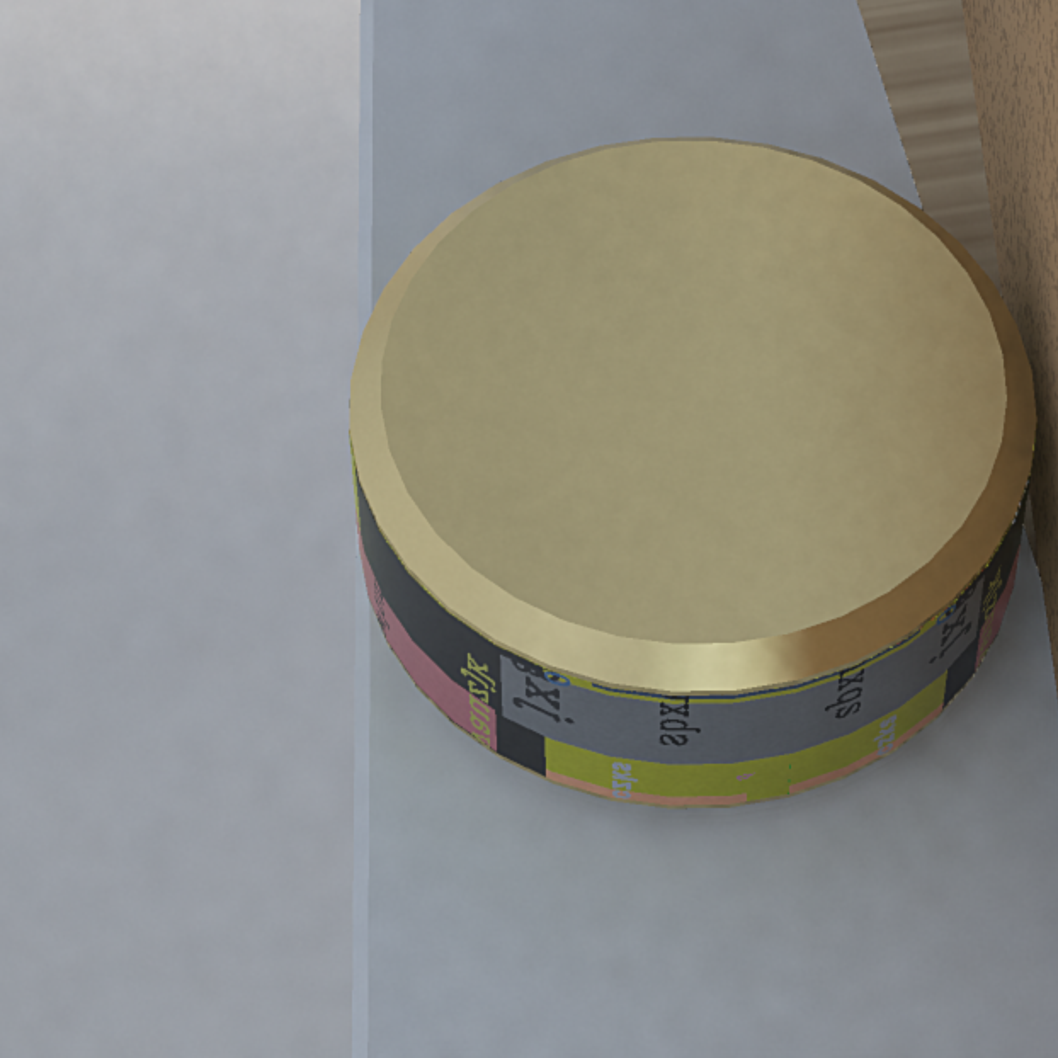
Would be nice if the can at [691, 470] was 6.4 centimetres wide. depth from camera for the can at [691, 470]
approx. 48 centimetres
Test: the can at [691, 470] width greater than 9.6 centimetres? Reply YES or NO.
NO
